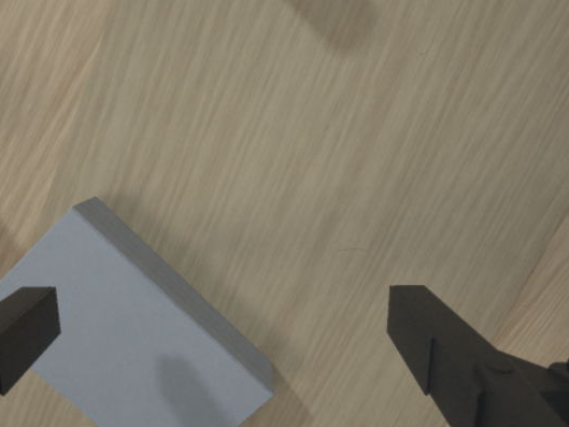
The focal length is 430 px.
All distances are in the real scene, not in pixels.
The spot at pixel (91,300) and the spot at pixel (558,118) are 21 cm apart.
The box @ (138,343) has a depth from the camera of 17 cm.
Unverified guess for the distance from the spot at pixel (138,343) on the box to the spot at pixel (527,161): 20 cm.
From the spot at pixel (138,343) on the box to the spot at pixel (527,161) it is 18 cm.
